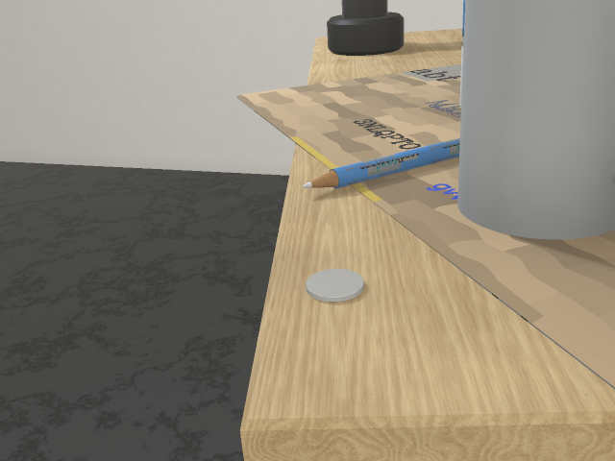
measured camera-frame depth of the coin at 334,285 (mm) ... 215
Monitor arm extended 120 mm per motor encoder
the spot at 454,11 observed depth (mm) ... 2594
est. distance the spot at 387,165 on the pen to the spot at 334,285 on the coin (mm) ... 111
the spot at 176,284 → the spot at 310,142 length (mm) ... 1875
